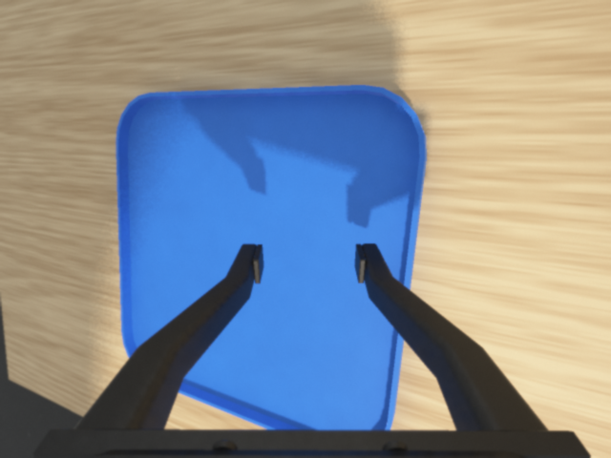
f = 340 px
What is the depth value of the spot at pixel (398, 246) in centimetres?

roughly 18 cm

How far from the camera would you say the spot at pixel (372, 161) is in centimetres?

roughly 18 cm

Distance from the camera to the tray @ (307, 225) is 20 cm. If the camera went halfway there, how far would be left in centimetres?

10 cm

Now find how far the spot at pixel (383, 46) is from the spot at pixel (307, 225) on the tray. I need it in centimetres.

roughly 10 cm

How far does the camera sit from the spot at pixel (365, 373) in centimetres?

roughly 20 cm

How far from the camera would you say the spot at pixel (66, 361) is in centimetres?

roughly 32 cm

